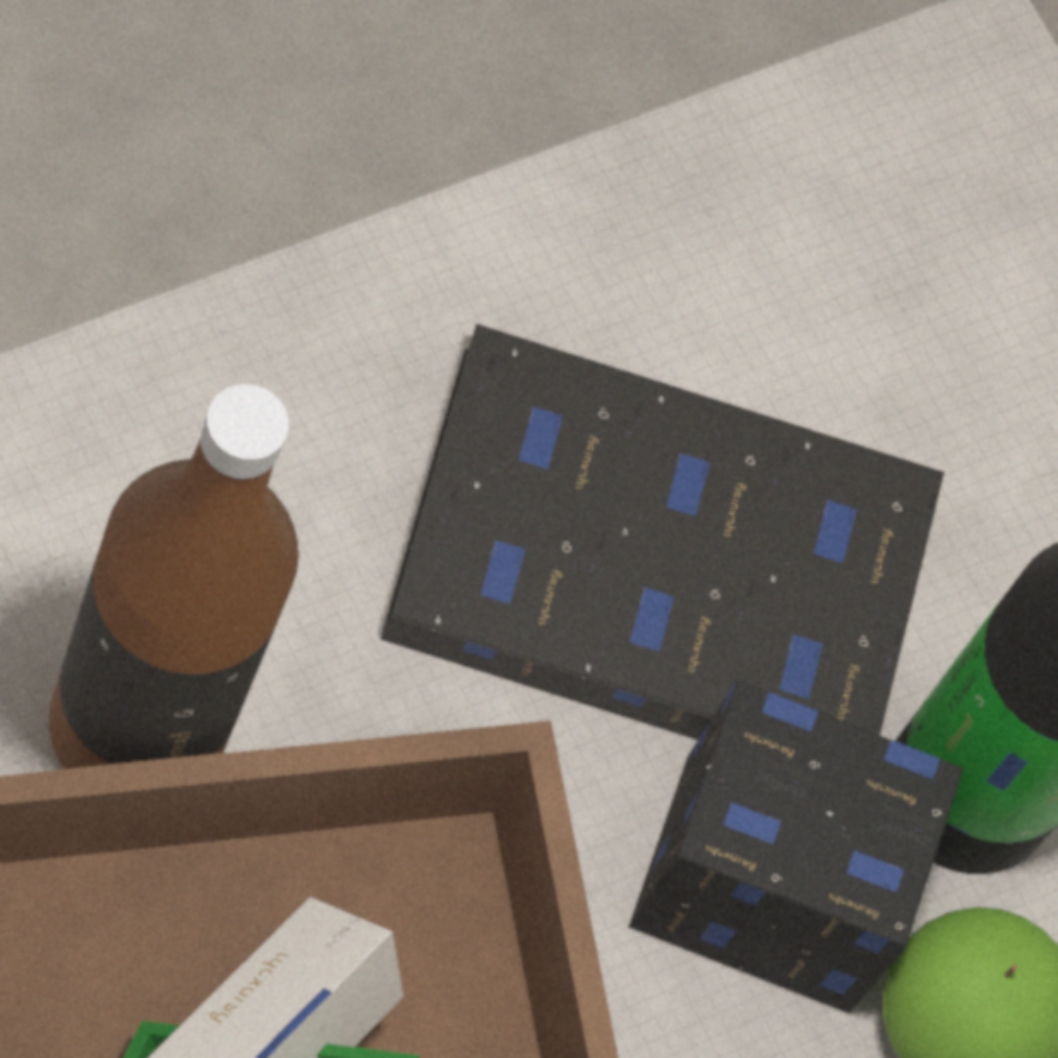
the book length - 0.21 meters.
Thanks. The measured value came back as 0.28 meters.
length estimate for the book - 0.28 meters.
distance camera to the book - 2.79 meters.
